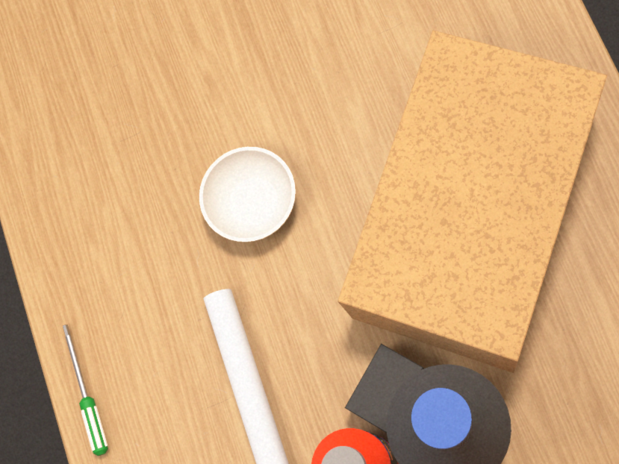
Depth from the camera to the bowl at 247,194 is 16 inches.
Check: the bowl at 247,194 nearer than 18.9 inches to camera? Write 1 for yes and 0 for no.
1

